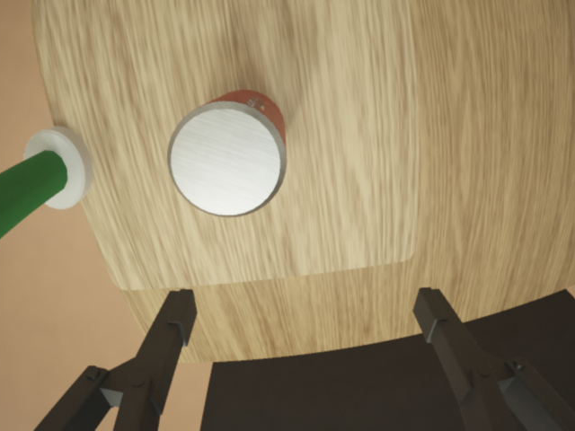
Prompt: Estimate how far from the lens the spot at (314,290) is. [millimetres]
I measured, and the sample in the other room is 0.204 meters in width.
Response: 368 millimetres

